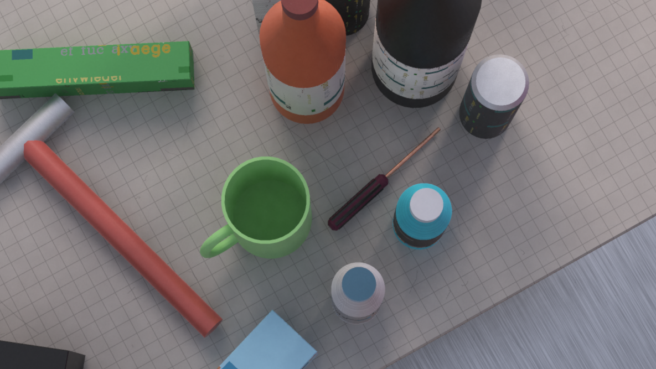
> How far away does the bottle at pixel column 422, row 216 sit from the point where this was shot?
Around 125.5 centimetres.
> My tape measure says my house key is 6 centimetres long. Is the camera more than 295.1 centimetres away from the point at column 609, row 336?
Nope.
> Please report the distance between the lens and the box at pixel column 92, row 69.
Around 136.2 centimetres.
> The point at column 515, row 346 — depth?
Around 206.2 centimetres.
